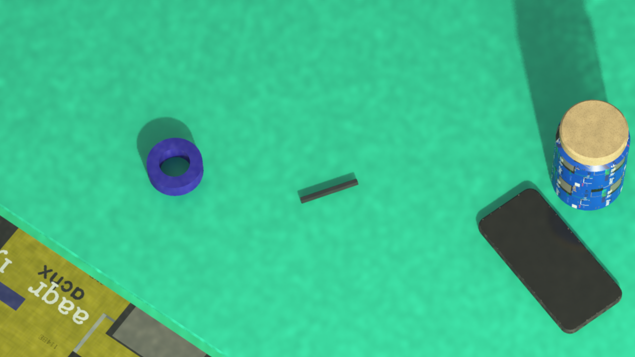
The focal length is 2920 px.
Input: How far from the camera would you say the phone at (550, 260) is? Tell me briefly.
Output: 2.95 meters from the camera.
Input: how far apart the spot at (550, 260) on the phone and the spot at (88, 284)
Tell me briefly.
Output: That's roughly 1.06 meters.
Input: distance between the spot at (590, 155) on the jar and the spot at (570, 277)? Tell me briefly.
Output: Just about 0.14 meters.
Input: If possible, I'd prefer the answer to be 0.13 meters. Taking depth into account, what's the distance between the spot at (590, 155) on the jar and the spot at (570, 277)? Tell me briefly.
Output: The distance is about 0.14 meters.
